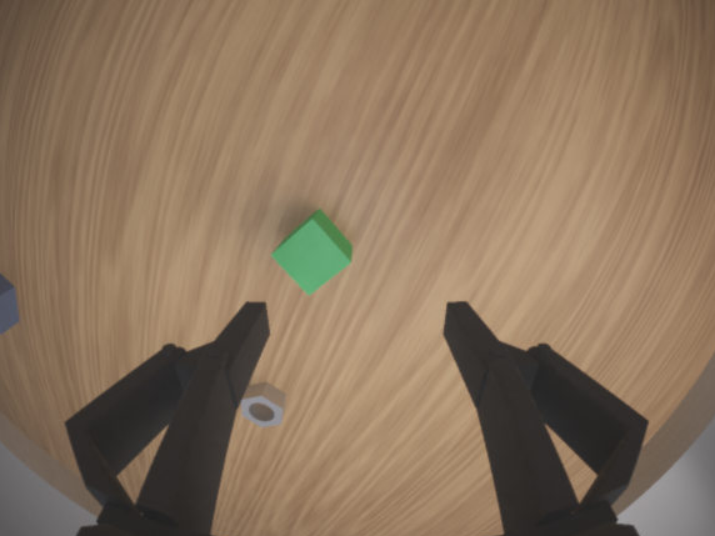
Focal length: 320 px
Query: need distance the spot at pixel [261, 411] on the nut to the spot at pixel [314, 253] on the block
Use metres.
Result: 0.153 m
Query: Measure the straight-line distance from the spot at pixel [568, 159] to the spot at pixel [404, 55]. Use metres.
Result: 0.122 m
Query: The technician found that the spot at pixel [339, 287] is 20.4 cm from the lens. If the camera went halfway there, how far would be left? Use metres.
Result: 0.102 m
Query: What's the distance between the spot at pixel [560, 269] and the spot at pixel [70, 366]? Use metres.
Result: 0.469 m
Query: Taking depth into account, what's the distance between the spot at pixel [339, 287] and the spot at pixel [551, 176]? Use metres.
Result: 0.155 m
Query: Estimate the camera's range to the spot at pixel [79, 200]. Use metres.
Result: 0.182 m
